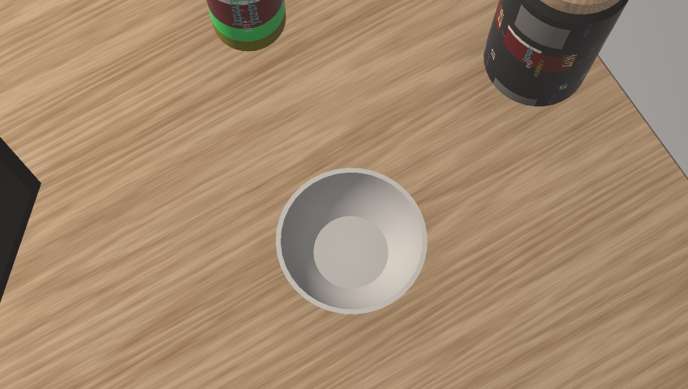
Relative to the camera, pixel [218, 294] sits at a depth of 63.9cm.
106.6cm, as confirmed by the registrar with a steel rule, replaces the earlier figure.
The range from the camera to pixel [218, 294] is 106.6cm.
